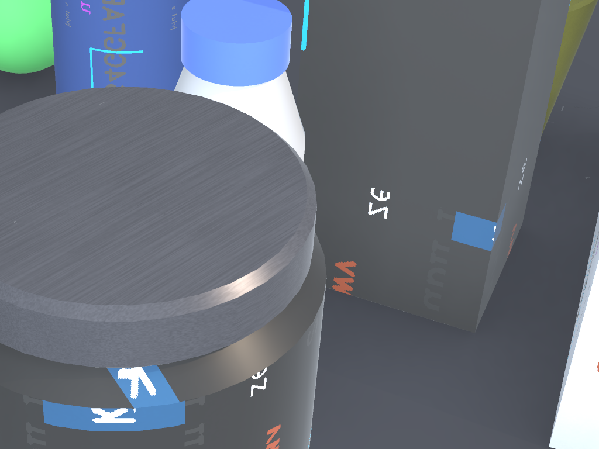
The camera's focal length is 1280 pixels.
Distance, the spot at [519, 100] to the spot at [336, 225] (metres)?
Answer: The spot at [519, 100] and the spot at [336, 225] are 0.083 meters apart.
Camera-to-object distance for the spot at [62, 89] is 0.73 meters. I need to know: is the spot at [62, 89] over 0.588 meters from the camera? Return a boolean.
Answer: true
